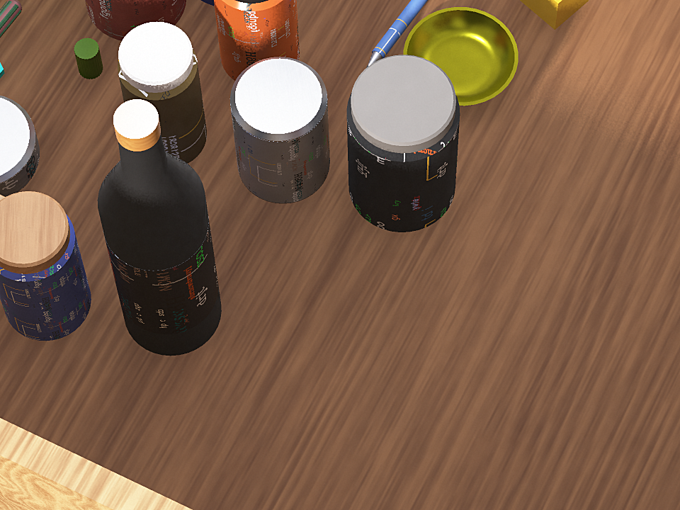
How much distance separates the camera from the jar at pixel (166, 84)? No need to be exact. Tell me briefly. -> Its depth is about 1.7 metres.
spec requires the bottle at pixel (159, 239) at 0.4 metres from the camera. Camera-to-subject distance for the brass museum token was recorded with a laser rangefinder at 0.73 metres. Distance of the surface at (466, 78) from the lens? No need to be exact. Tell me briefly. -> Depth: 1.9 metres.
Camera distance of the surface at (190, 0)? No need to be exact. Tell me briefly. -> Estimated at 1.9 metres.
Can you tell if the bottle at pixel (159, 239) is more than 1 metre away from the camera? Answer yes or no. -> Yes.
